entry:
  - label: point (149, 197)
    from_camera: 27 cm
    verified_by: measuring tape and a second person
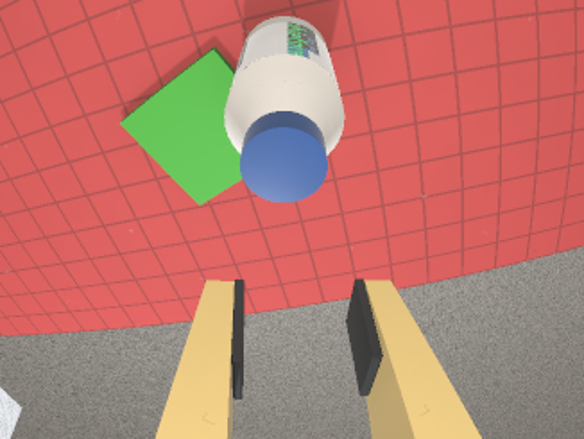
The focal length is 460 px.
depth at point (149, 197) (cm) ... 27
